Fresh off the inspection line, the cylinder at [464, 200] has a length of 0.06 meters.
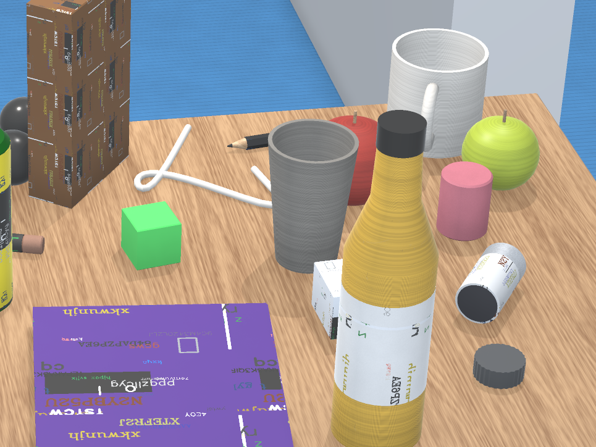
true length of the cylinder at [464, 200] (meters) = 0.06
